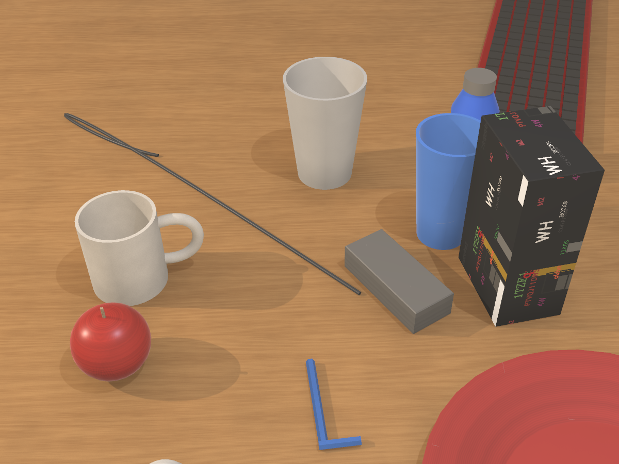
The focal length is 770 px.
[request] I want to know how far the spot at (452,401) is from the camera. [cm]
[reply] 56.7
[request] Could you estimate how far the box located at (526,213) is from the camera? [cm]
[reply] 56.4
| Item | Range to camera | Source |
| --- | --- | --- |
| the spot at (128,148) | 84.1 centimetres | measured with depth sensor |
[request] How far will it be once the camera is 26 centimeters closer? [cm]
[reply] 58.1
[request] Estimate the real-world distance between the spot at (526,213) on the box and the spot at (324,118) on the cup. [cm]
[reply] 23.1
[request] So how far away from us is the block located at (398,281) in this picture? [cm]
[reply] 65.1
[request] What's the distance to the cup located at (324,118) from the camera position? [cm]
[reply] 71.7
